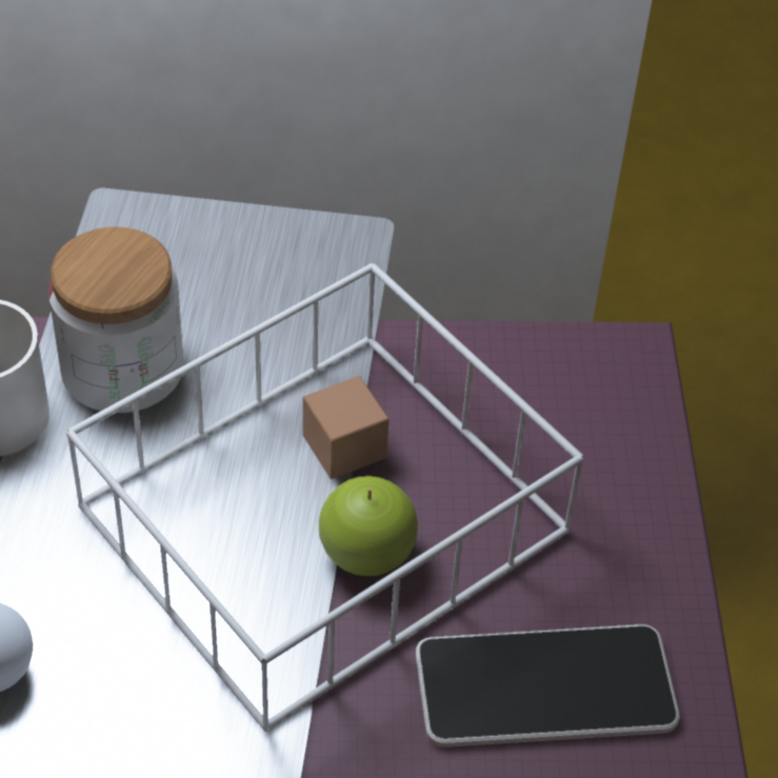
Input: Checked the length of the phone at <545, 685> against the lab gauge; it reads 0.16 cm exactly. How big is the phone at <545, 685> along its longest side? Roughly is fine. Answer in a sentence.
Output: Roughly 0.16 metres. The 0.16 cm figure must have the wrong number or unit.
